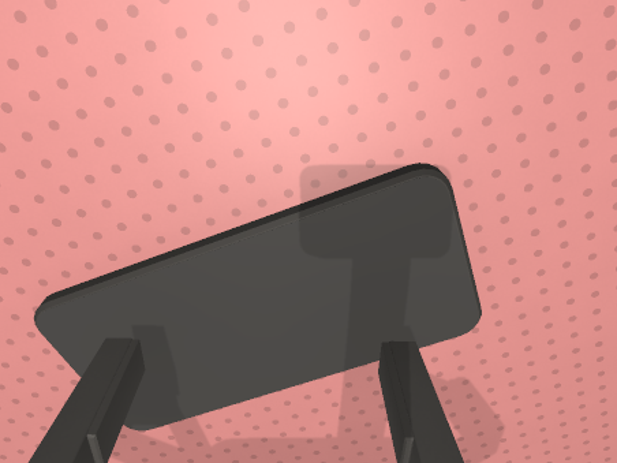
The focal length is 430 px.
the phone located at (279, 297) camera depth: 152 mm
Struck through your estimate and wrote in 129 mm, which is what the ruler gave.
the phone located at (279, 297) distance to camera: 129 mm
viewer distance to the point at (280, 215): 119 mm
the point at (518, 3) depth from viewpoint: 98 mm
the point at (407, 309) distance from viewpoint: 134 mm
